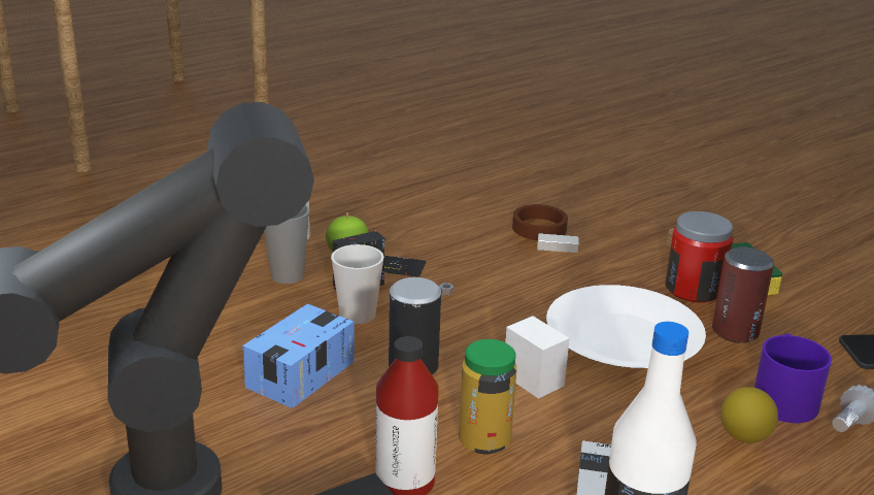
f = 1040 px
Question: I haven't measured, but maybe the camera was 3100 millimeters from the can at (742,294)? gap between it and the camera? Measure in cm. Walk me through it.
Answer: Physical size ≈ 13.4 cm
Opposite edges: (733, 342), (751, 247)
Size in pixels = √((751 − 733)² + (342 − 247)²) = 97 px
Distance from the camera = focal length × physical size ÷ size in pixels = 1040 × 13.4 ÷ 97 = 143.7 cm
